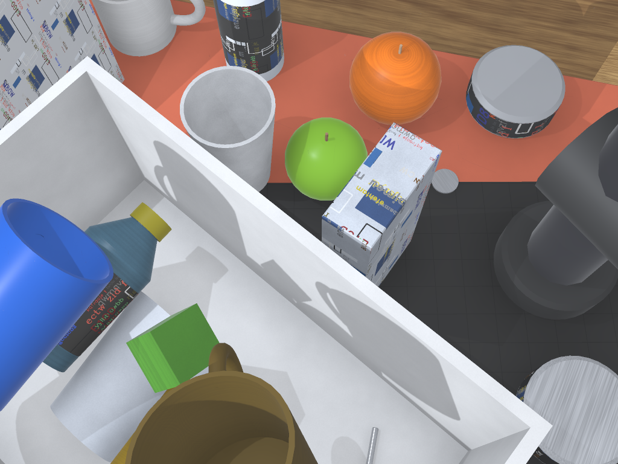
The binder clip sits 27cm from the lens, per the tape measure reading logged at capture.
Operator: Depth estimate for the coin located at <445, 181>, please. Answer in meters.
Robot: 0.616 metres
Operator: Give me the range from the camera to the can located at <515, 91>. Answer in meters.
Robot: 0.614 metres
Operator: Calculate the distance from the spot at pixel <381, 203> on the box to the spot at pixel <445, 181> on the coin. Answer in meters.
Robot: 0.204 metres
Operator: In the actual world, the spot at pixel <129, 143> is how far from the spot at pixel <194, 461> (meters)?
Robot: 0.263 metres
